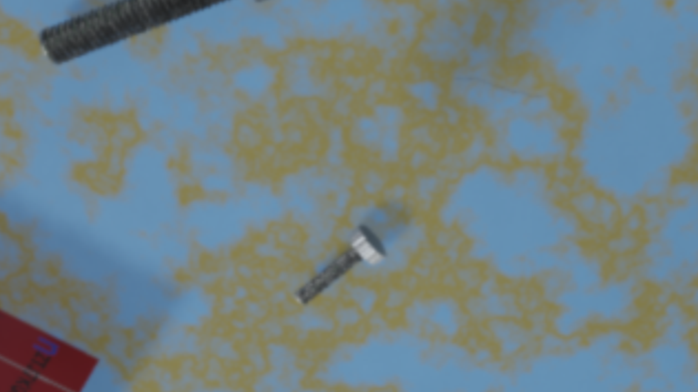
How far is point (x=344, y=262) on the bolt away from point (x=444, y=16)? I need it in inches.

2.3

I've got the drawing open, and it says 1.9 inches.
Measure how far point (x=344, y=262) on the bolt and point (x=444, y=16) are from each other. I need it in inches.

1.9

